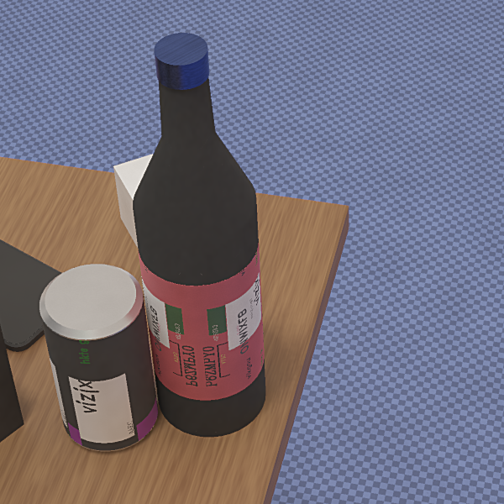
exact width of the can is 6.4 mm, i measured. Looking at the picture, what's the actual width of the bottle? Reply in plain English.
7.4 cm wide.

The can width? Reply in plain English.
Roughly 6.4 cm. The 6.4 mm figure must have the wrong number or unit.

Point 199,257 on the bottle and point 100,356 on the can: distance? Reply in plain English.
The distance is about 10 cm.

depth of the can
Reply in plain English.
90.4 cm.

